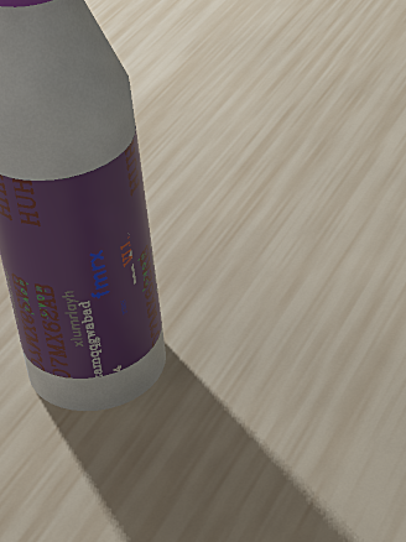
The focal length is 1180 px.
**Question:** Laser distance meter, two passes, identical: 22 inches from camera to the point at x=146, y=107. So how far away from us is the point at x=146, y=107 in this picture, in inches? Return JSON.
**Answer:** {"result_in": 22}

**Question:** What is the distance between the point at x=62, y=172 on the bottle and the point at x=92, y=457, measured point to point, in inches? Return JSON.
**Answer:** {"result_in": 3.9}

